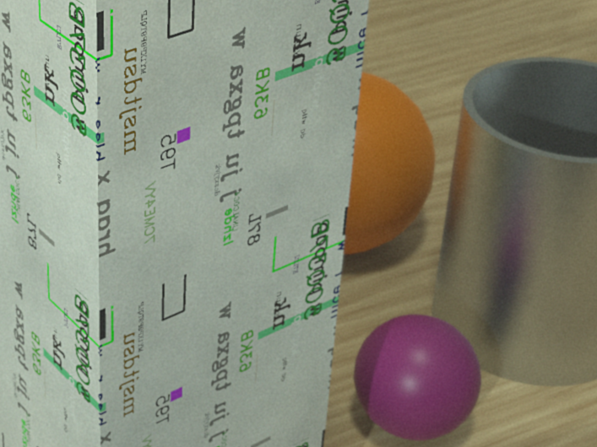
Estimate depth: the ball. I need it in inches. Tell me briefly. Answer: That's 17.3 in.
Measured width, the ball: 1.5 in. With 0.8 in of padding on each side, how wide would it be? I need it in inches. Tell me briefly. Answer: It works out to 3.1 in.
